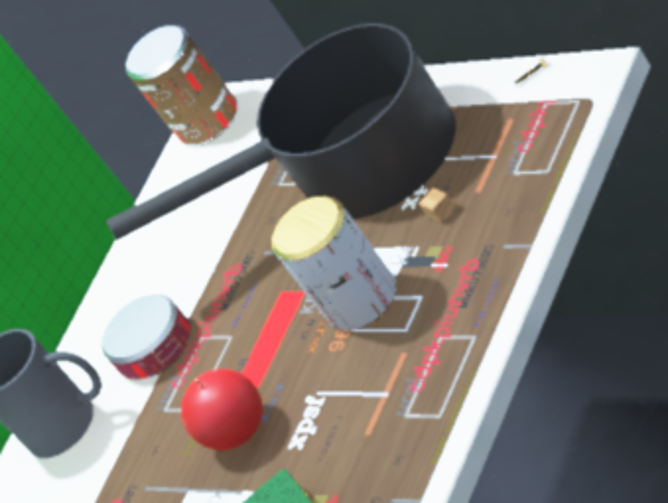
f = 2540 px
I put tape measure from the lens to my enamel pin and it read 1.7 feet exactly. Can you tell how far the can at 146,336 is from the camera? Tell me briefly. Looks like 8 feet.
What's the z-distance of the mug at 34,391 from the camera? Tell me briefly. Around 8 feet.
